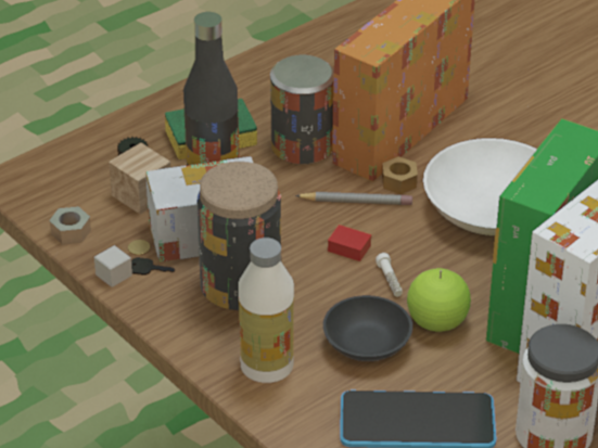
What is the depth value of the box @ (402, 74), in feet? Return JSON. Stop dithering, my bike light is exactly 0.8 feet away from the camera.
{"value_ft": 7}

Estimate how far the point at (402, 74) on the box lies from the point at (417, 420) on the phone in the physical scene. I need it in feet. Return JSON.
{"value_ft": 1.5}

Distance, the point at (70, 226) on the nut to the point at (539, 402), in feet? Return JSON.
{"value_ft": 1.9}

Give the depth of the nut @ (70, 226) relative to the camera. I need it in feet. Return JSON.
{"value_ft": 6.8}

